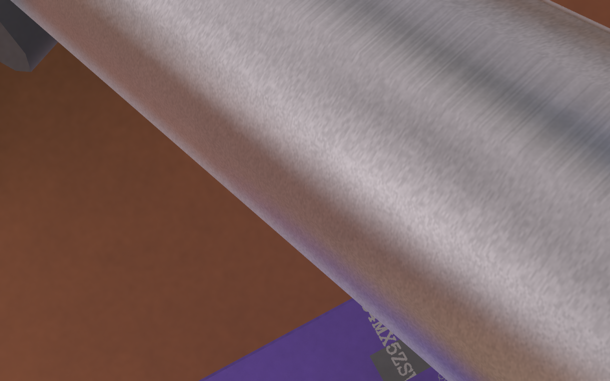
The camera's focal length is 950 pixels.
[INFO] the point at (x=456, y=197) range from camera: 177 mm.
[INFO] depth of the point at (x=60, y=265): 1476 mm.
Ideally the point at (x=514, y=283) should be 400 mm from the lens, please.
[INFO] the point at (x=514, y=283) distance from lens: 167 mm.
